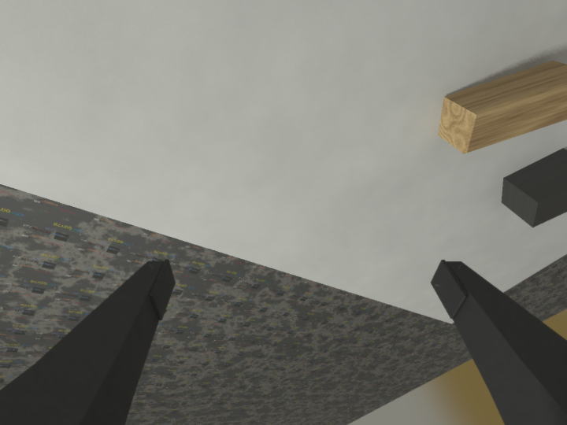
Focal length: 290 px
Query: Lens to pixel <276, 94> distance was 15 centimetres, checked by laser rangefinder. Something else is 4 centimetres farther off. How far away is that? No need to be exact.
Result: 19 centimetres.
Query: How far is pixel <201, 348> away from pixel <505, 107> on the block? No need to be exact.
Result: ~193 centimetres.
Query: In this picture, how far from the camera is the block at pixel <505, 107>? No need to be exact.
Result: ~15 centimetres.
